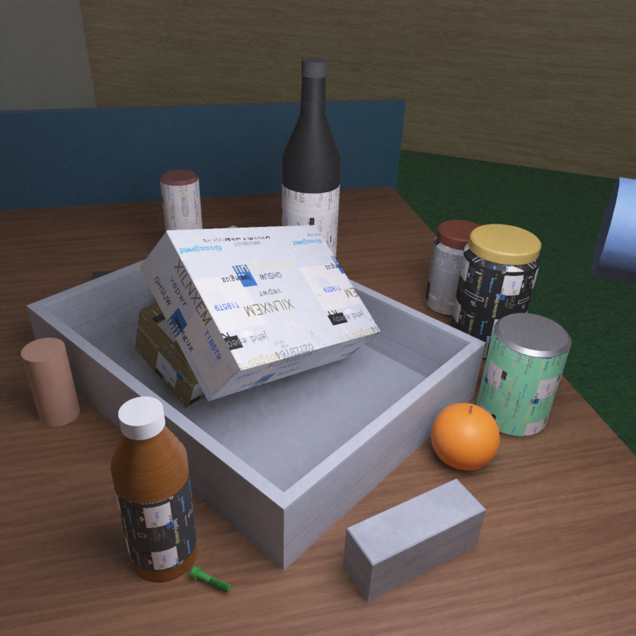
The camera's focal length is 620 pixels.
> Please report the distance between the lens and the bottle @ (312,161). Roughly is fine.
0.76 m.
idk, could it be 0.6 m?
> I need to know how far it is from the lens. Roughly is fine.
0.76 m.
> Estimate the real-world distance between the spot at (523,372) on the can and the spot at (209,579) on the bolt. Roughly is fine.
0.34 m.
